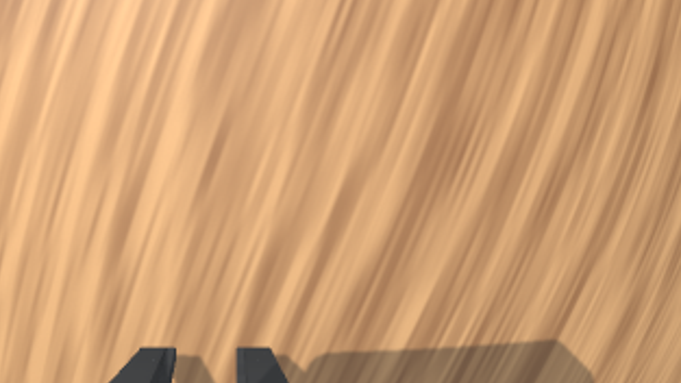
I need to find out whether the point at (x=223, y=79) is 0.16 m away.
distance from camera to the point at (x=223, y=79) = 0.14 m
